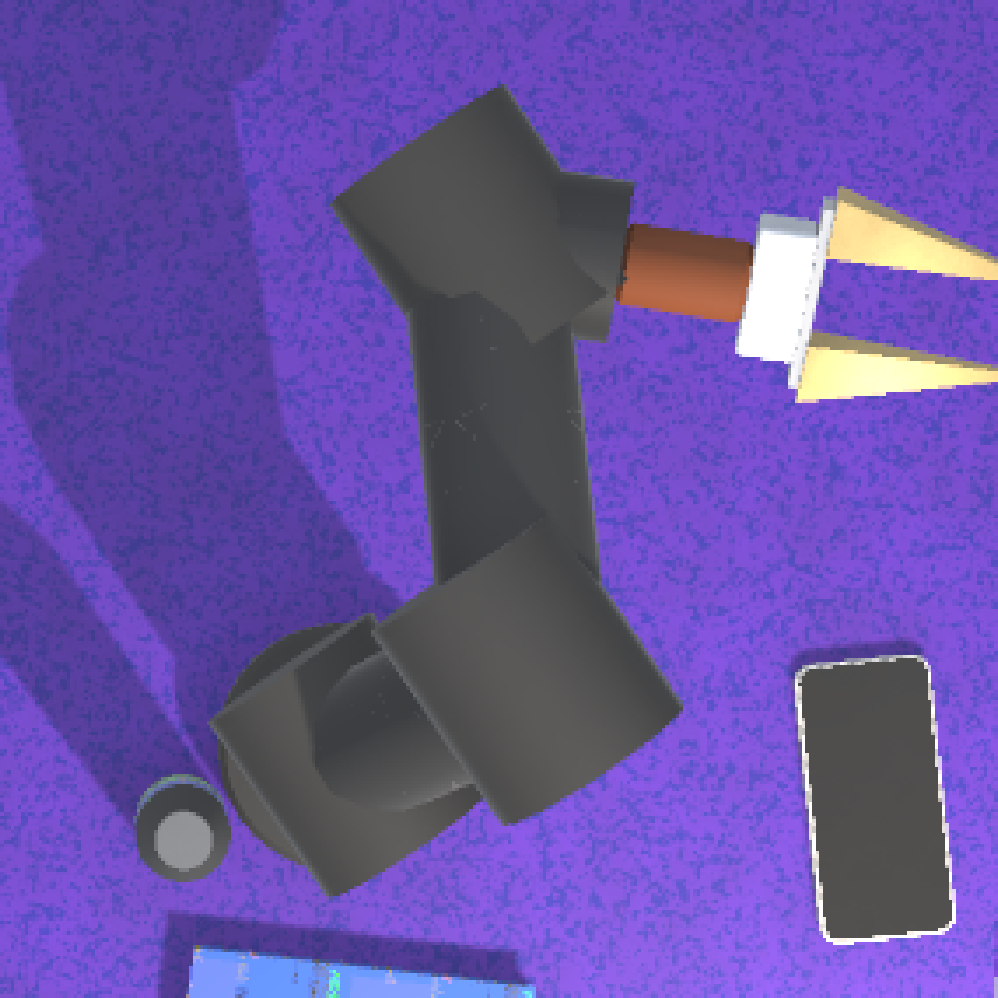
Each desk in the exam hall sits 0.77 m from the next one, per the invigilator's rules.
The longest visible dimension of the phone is 0.16 m.
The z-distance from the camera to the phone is 1.91 m.
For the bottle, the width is 0.05 m.
